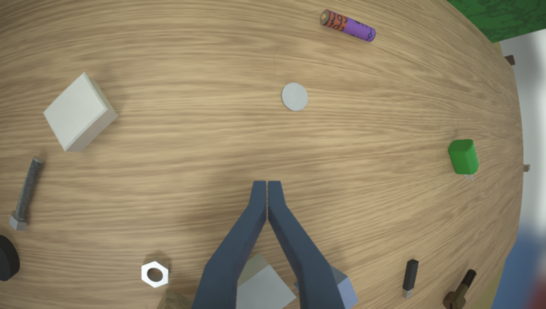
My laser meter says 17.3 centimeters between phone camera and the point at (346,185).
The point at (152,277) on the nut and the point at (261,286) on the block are 6.8 centimeters apart.
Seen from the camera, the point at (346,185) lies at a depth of 17.3 centimeters.
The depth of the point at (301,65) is 16 centimeters.
